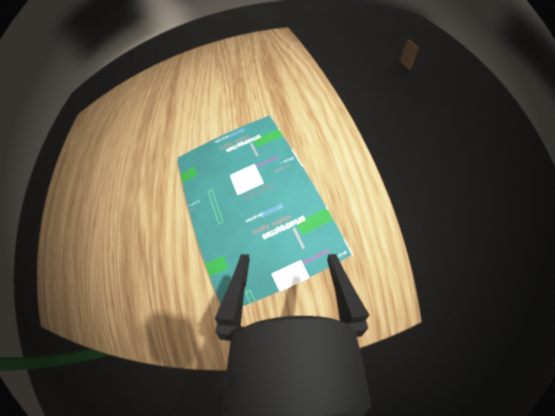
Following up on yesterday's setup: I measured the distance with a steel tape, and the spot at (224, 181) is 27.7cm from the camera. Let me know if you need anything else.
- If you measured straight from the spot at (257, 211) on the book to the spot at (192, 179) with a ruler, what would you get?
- 11.7cm
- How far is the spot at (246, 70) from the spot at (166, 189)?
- 32cm
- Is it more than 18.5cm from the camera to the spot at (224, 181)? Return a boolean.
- true
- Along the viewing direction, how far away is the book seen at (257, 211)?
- 25.7cm
